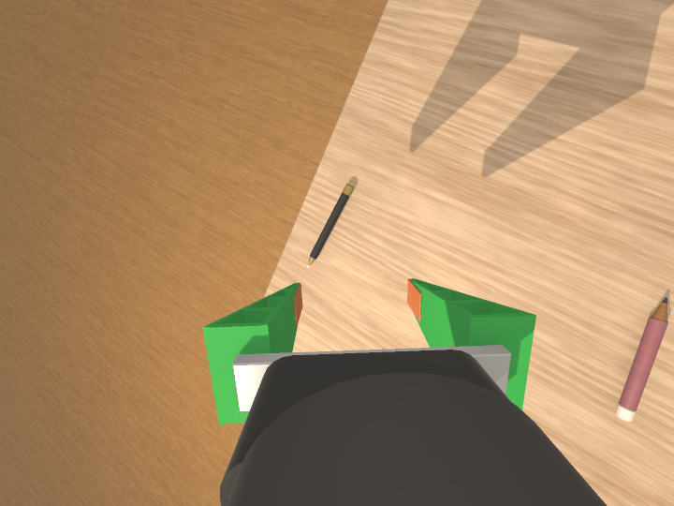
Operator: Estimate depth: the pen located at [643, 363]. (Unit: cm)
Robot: That's 19.5 centimetres.
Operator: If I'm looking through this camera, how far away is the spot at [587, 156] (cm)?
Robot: I'd estimate 20.2 centimetres.
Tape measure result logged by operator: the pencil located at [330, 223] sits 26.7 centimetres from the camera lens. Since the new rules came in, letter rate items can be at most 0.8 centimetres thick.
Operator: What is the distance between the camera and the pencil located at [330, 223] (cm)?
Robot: 26.7 centimetres.
